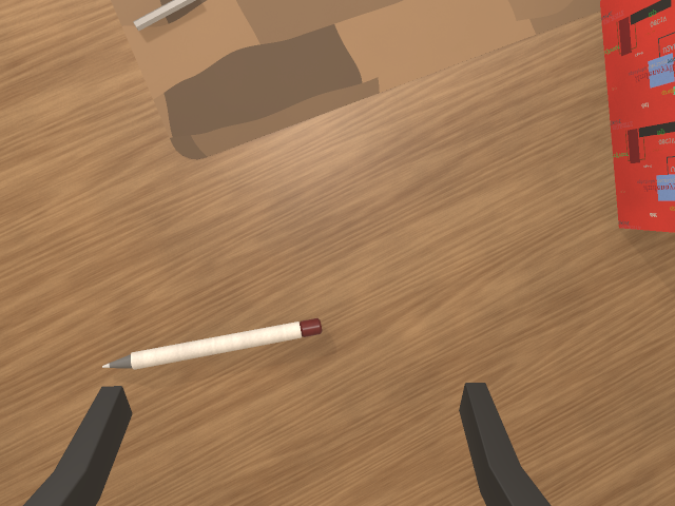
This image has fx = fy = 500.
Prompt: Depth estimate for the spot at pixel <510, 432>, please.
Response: 28.3 cm from the camera.

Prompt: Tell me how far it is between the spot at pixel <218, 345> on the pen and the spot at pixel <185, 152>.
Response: About 9.4 cm apart.

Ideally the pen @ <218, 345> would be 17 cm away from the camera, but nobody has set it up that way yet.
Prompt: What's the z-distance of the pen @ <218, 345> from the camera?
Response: The camera is 24.3 cm from the pen @ <218, 345>.

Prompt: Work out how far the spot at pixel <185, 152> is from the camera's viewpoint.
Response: 23.9 cm from the camera.

